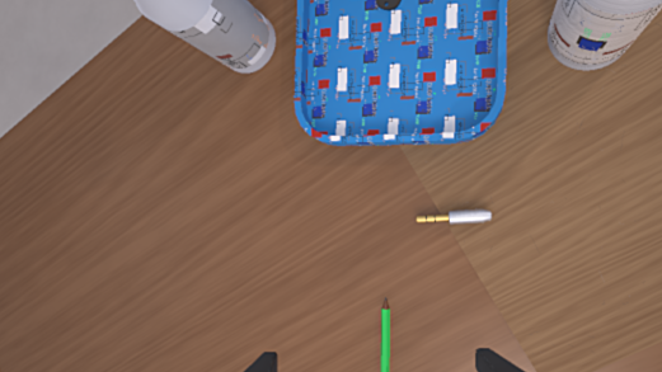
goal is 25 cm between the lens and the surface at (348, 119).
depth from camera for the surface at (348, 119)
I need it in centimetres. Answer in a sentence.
Relative to the camera, the surface at (348, 119) sits at a depth of 44.1 centimeters.
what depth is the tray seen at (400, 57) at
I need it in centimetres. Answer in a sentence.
In camera coordinates, the tray seen at (400, 57) has a depth of 42.8 centimeters.
